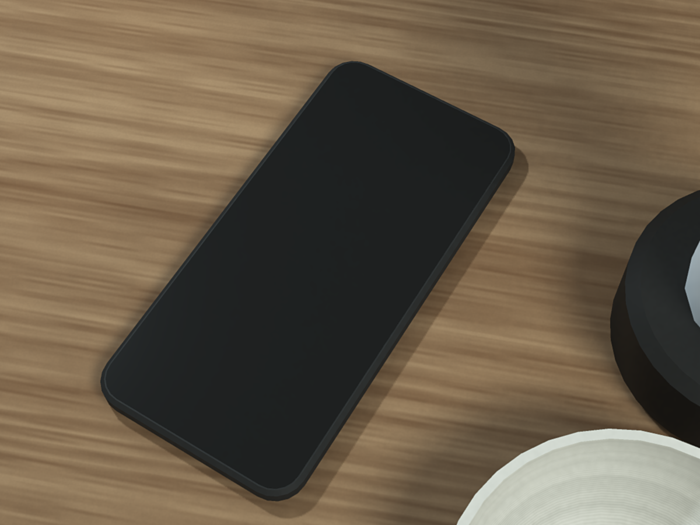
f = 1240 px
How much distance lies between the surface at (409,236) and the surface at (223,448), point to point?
9.6 centimetres
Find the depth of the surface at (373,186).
42.9 centimetres
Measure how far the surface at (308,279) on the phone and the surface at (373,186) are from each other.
4.2 centimetres
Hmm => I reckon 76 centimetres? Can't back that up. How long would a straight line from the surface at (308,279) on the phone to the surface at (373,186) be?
4.2 centimetres
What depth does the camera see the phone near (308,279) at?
41.2 centimetres
